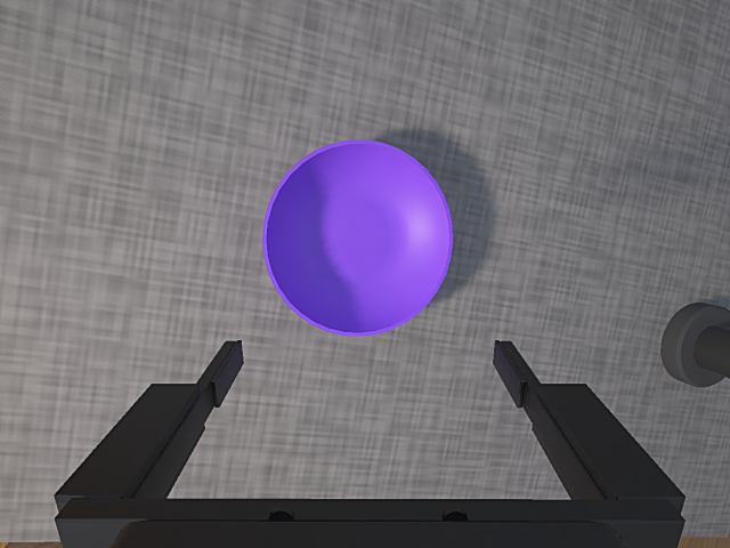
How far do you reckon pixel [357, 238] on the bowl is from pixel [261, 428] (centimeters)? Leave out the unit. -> 18
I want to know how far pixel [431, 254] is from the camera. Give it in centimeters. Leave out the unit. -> 35.4
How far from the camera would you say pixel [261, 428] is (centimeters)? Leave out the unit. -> 35.9
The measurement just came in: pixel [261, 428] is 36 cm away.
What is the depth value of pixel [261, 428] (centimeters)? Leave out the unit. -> 36
